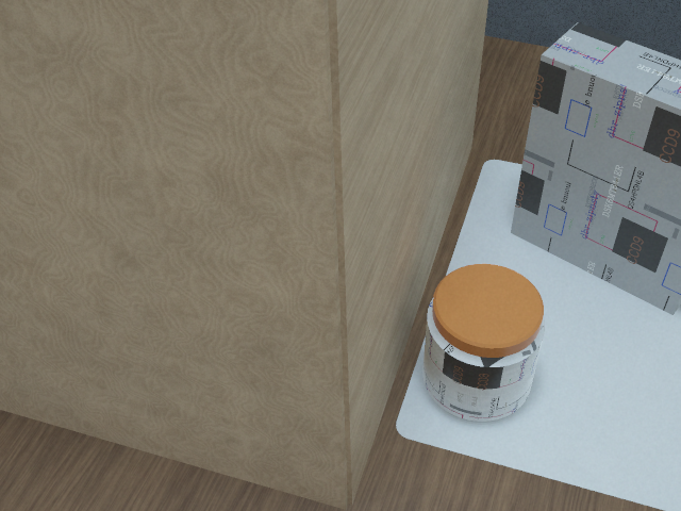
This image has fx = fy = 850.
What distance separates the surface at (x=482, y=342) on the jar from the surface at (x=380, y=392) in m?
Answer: It comes to 0.091 m.
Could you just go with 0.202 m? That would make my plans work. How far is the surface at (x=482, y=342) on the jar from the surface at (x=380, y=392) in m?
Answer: 0.091 m or so.
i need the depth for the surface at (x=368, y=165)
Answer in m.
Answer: It's roughly 0.44 m from the lens.
